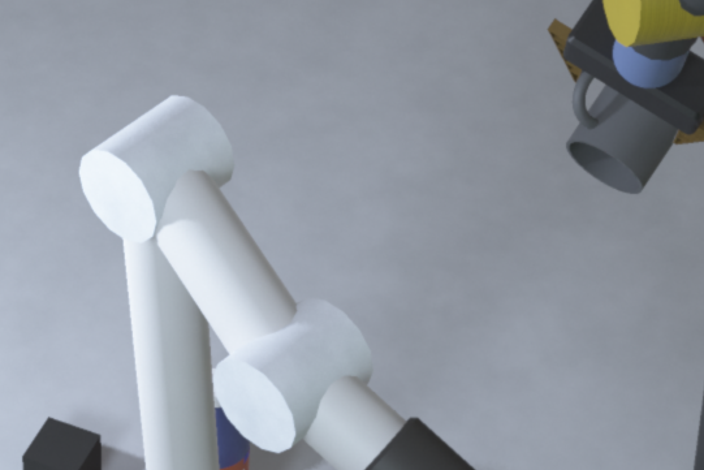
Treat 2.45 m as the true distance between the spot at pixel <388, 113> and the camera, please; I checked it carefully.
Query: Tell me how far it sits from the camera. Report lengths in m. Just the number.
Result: 2.45
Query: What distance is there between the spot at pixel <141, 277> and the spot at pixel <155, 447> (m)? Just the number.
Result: 0.15
